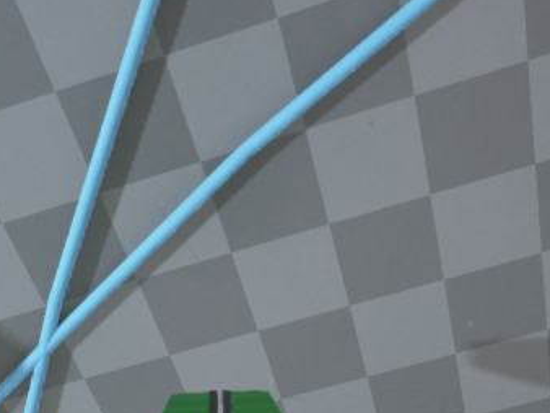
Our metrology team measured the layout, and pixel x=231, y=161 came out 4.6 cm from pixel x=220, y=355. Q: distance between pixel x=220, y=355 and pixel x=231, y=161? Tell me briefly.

In the real scene, pixel x=220, y=355 and pixel x=231, y=161 are separated by 4.6 cm, point to point.

